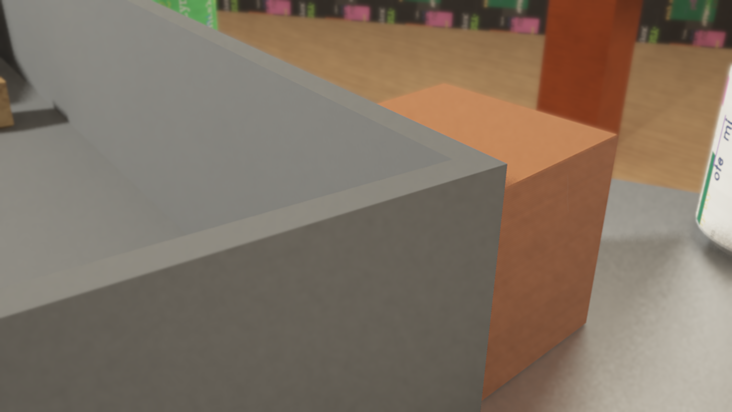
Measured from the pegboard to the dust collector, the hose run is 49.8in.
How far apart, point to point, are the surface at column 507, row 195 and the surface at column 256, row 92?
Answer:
approximately 2.7in
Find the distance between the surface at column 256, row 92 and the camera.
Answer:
approximately 7.5in
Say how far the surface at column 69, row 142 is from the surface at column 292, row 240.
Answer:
approximately 9.8in
